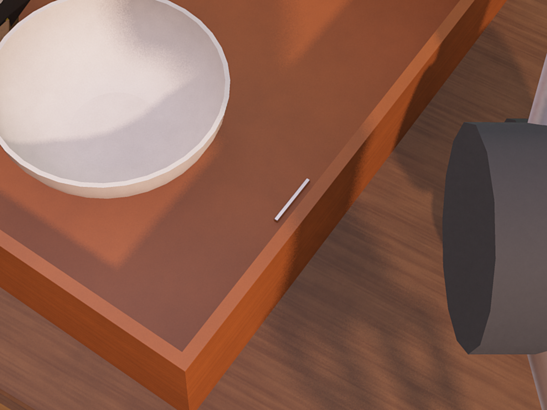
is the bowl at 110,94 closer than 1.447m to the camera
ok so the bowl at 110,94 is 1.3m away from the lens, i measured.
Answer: Yes
